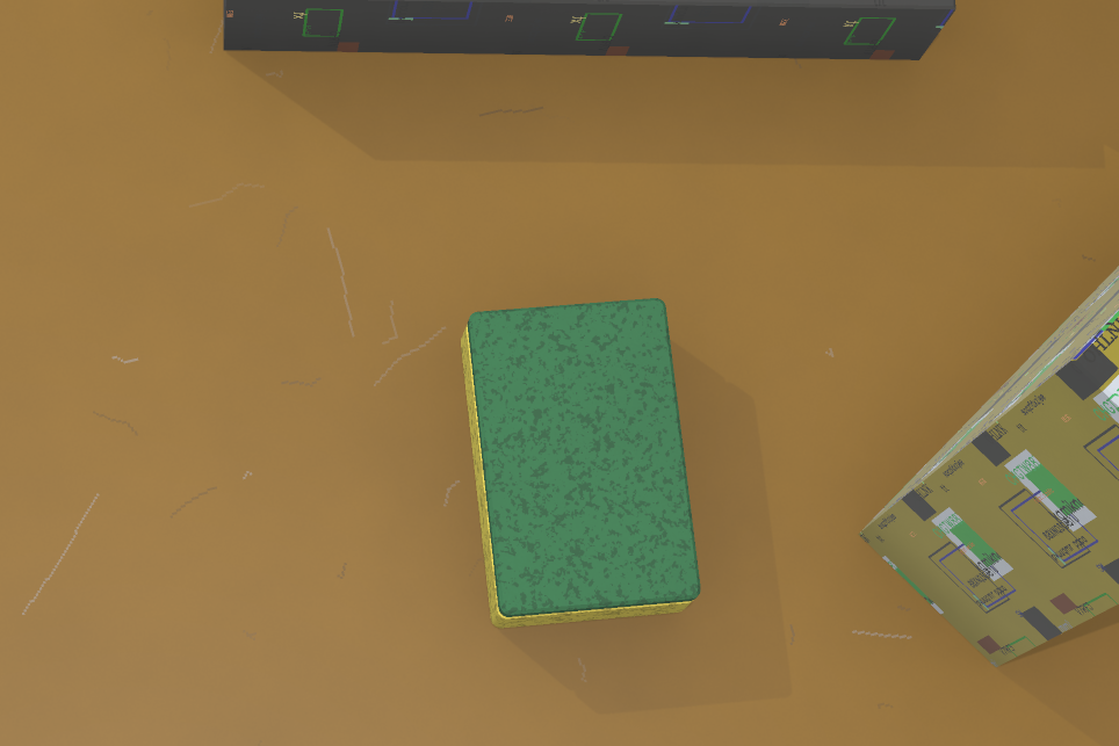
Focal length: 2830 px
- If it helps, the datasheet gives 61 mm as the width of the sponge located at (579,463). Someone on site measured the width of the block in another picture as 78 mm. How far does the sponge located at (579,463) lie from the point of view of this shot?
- 823 mm
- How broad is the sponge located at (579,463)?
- 61 mm
